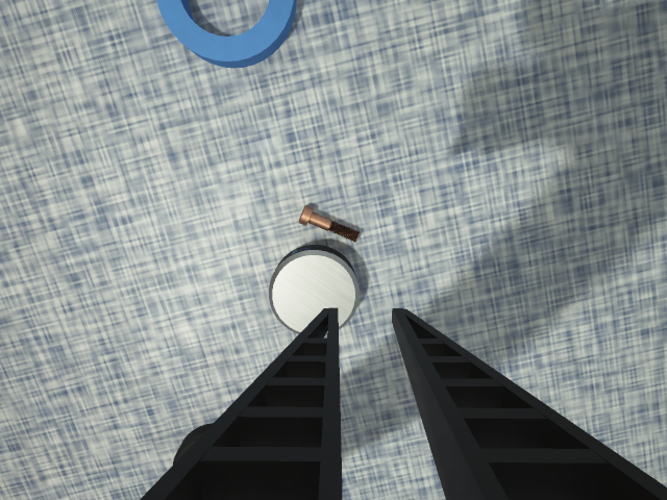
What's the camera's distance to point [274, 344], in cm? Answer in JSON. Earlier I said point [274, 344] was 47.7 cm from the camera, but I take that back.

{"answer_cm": 42.7}

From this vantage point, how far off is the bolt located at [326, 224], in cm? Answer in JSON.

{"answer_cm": 38.8}

